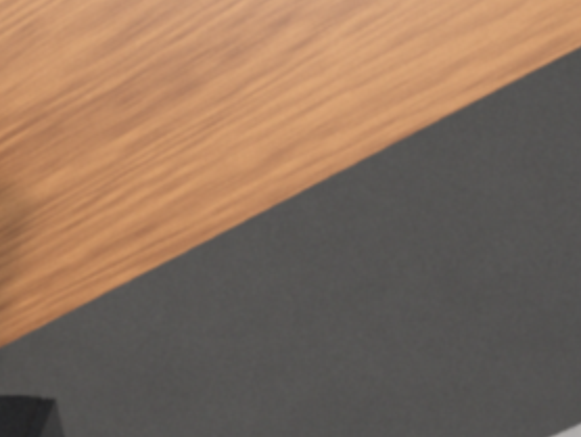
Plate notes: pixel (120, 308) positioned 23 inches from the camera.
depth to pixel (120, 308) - 23 inches
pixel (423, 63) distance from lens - 18 inches
